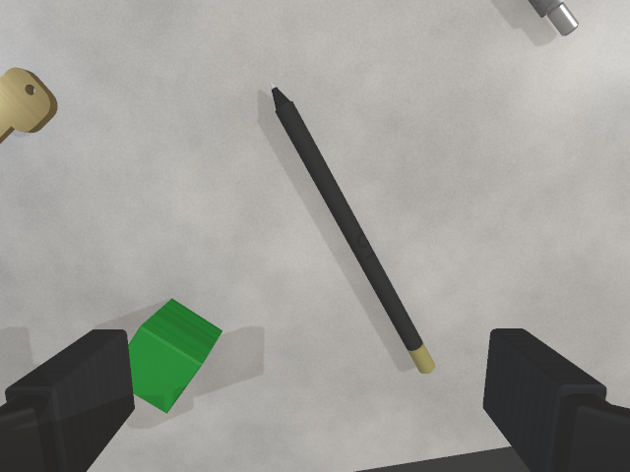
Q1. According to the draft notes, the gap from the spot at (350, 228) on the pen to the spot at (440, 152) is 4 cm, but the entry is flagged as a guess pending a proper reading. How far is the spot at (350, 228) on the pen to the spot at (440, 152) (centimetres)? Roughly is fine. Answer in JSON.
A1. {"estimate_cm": 5}

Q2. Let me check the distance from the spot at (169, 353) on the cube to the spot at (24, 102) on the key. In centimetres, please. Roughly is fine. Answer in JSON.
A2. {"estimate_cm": 12}

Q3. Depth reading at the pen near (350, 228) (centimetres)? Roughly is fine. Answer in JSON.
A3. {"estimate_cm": 13}

